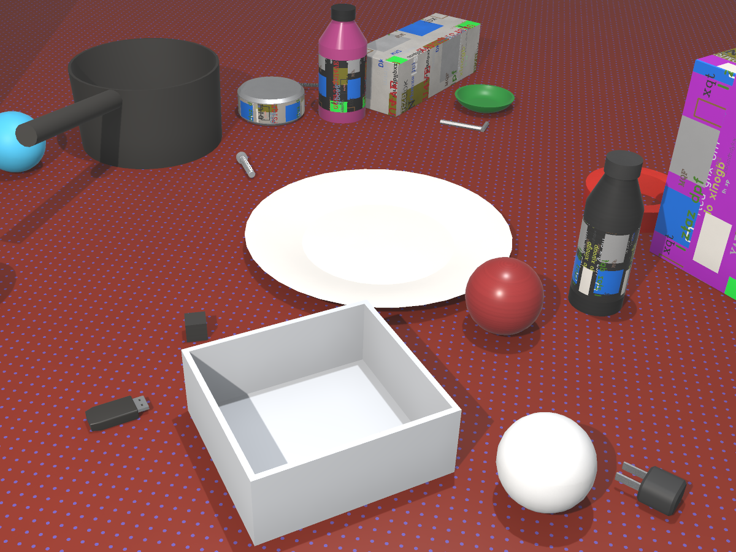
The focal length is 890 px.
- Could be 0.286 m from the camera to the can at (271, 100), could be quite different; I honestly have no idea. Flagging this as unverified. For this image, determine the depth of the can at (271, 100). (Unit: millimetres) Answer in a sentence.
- The can at (271, 100) sits about 1095 mm away.
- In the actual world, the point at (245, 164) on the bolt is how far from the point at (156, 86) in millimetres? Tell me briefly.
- About 209 mm apart.
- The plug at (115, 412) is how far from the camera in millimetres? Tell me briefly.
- Maybe 662 mm.
